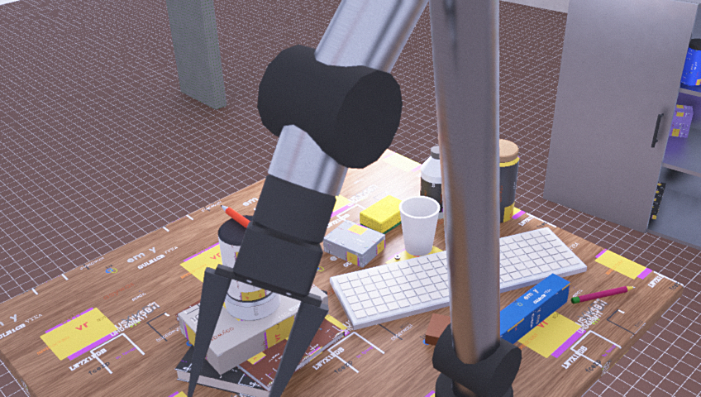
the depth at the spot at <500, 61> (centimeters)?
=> Its depth is about 382.4 cm.
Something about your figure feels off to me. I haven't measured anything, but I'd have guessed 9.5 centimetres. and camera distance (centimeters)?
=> It's 382.4 cm away.
